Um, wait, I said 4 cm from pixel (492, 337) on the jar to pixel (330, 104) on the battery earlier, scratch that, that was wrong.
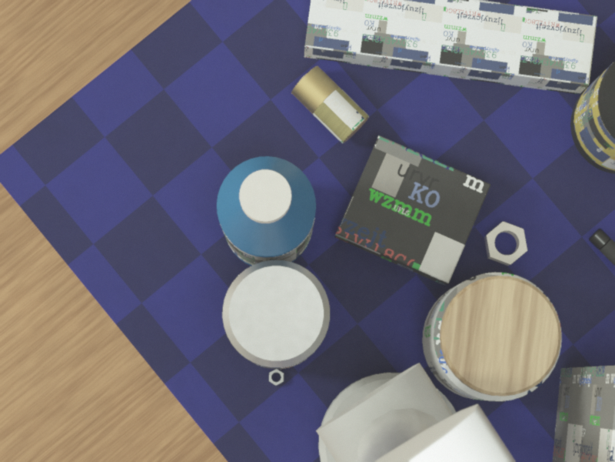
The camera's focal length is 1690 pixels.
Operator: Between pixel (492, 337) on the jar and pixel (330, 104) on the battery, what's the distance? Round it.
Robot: Close to 21 cm.
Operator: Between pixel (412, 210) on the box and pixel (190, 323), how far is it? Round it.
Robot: They're about 17 cm apart.
